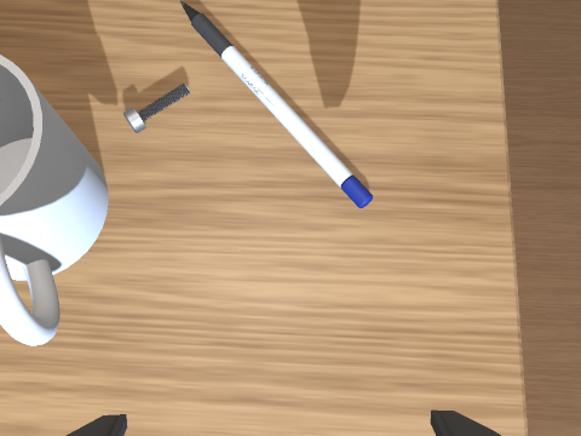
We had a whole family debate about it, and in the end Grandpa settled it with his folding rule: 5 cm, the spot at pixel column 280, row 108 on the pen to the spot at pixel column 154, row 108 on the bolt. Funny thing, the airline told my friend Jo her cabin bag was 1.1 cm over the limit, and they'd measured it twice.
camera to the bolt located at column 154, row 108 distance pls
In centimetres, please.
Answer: 23.9
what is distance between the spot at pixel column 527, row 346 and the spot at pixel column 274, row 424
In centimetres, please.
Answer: 82.3
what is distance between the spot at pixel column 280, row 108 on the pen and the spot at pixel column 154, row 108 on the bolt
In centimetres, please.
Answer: 5
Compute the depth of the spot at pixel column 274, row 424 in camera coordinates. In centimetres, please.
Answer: 21
